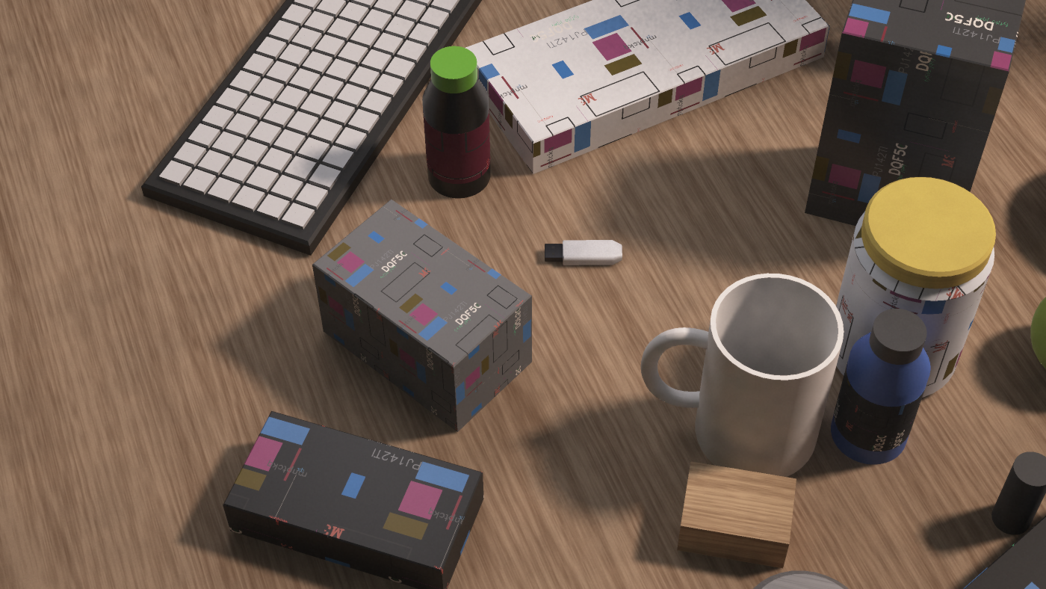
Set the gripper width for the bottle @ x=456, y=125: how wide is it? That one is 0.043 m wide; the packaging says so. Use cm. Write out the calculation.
Physical size ≈ 4.3 cm (as stated)
There's nothing to calculate: the width is 4.3 cm.
